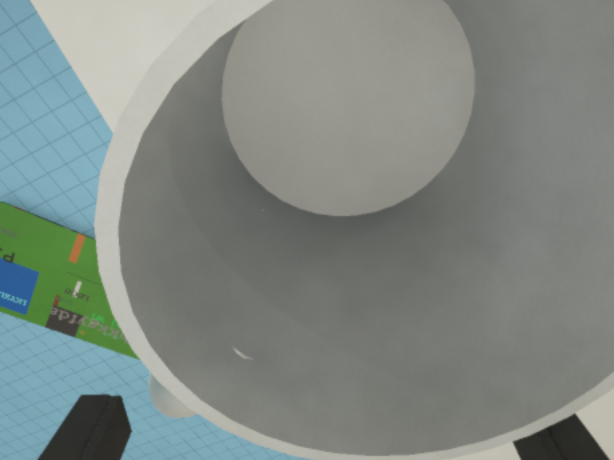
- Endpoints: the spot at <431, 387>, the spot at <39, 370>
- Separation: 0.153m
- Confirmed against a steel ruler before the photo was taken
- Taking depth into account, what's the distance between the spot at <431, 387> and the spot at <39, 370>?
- 0.153m
